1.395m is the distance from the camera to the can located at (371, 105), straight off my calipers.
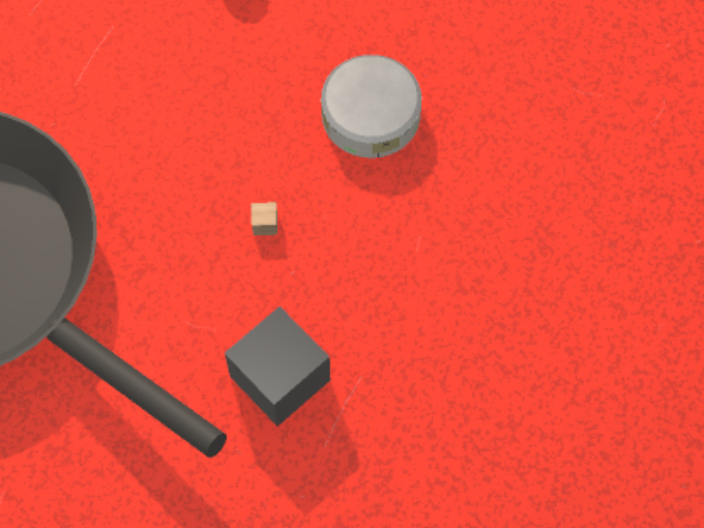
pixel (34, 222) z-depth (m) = 1.385
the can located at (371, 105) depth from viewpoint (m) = 1.395
